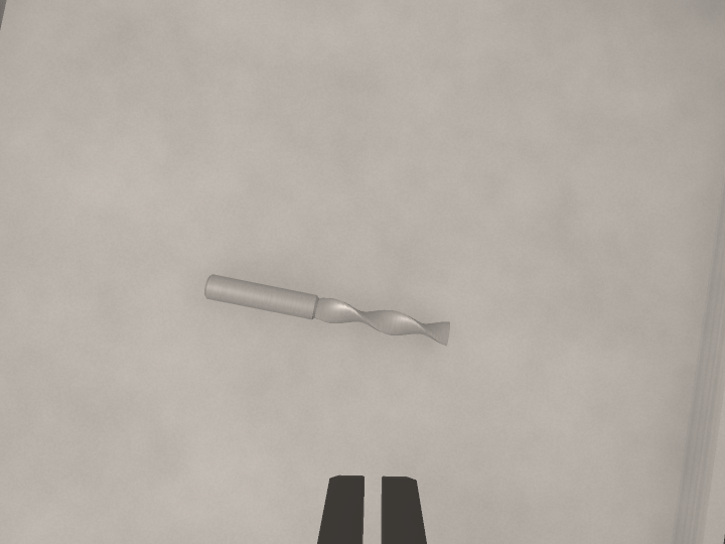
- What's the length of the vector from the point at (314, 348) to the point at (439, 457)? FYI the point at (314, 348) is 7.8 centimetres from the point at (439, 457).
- 7.8 centimetres
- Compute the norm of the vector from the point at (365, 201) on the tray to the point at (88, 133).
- 13.3 centimetres
